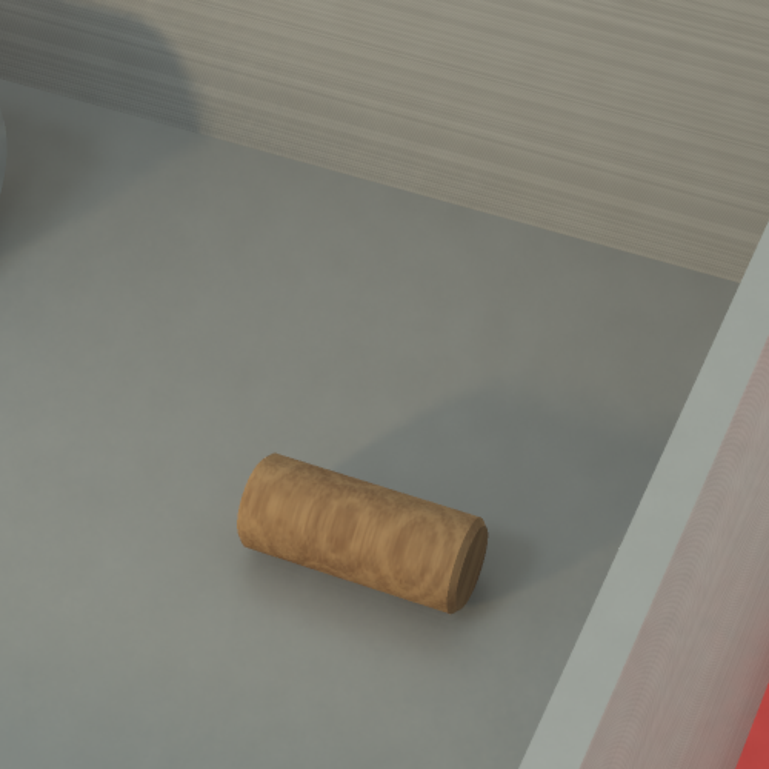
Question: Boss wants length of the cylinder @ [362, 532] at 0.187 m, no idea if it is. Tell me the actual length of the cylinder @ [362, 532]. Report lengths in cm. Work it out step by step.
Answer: Depth ≈ 50.9 cm
Endpoints: (243, 493), (479, 570)
Apparent span = sqrt((479 - 243)^2 + (570 - 493)^2) = 248 px
Focal length ≈ 2320 px
Actual span = depth * apparent span / focal length = 50.9 * 248 / 2320 = 5.4 cm
